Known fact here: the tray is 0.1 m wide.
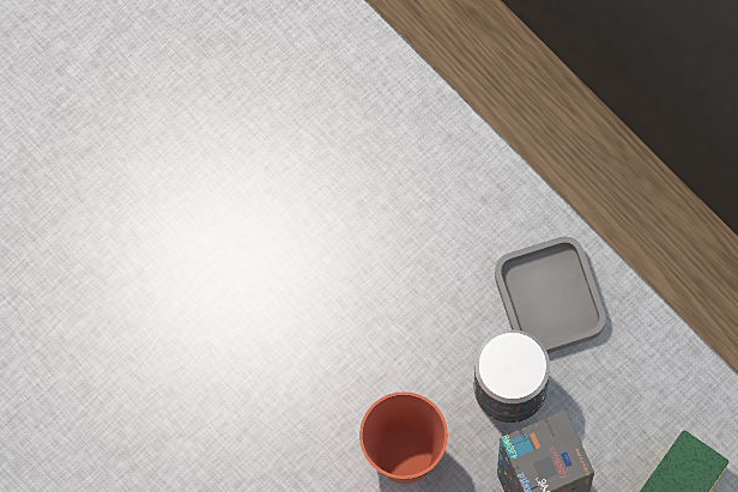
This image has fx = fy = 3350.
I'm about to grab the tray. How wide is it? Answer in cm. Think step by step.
Actual size ≈ 10.0 cm (as stated)
Answer: 10.0 cm
